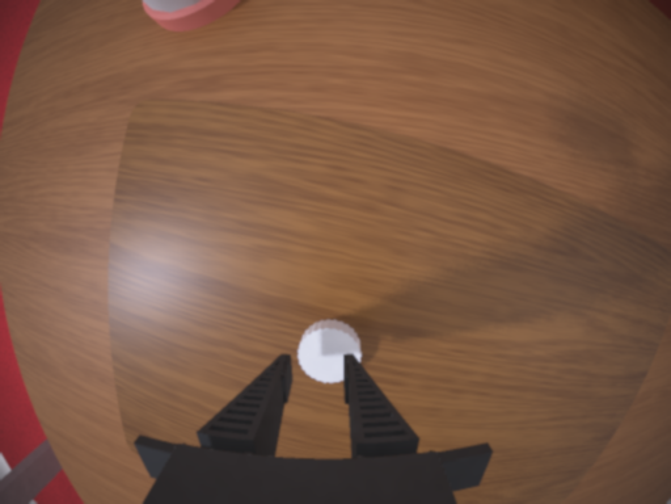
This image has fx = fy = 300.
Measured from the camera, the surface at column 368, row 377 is 13 cm away.
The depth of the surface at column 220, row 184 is 18.4 cm.
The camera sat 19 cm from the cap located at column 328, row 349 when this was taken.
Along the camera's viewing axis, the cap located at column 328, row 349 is 19 cm out.
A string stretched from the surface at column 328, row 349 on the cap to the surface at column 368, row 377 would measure 5.8 cm.
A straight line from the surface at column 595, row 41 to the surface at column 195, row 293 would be 41.7 cm long.
